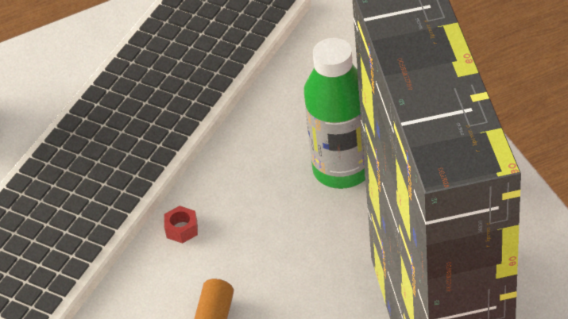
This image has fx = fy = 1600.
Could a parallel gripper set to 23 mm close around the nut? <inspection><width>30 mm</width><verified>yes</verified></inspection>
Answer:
no
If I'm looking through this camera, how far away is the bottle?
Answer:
about 1427 mm
